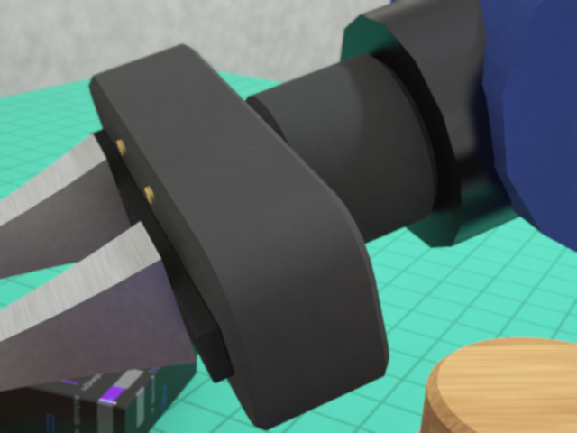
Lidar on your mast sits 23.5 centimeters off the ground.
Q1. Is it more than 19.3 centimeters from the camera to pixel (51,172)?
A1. Yes

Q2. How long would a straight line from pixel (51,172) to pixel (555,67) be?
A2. 15.8 centimeters

